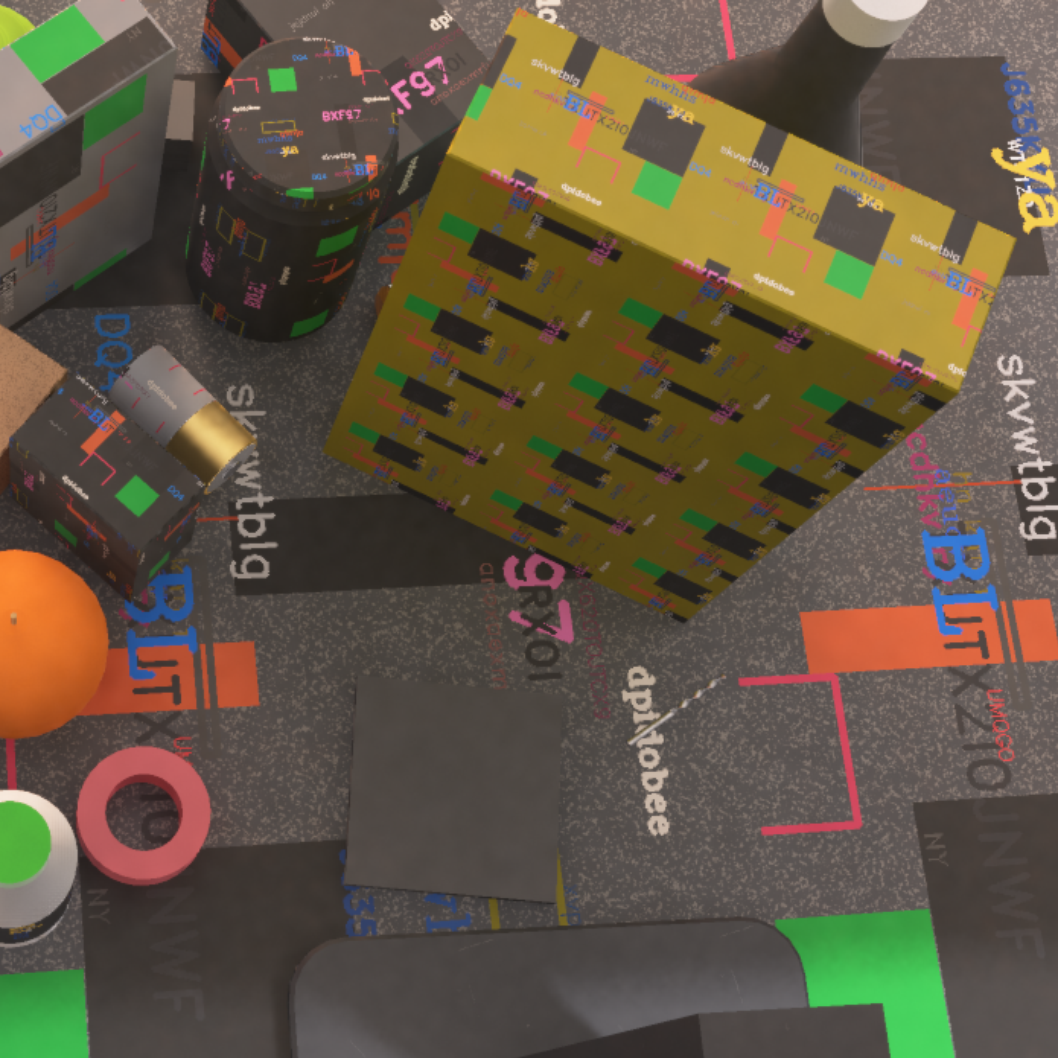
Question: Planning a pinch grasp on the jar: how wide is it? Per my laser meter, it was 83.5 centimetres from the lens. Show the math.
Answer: Depth: about 83.5 cm (from the question)
Opposite edges: (199, 173), (379, 205)
Span in pixels = sqrt((379 - 199)^2 + (205 - 173)^2) = 183 px
Focal length: about 2080 px
Real span = depth * span in pixels / focal length = 83.5 * 183 / 2080 = 7.3 cm
